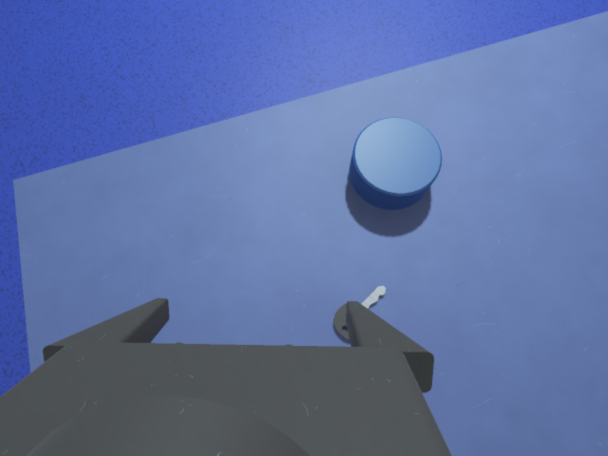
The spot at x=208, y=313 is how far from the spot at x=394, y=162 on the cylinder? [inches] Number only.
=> 6.8
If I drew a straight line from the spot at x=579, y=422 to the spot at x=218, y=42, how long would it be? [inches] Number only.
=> 16
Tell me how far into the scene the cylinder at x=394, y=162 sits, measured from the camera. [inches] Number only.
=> 10.7
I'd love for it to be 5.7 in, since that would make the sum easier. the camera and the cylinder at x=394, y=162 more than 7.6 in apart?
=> yep
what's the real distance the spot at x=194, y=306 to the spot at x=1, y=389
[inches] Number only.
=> 5.4
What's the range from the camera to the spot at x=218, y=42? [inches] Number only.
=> 13.7
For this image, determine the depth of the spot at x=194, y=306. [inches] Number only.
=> 10.7
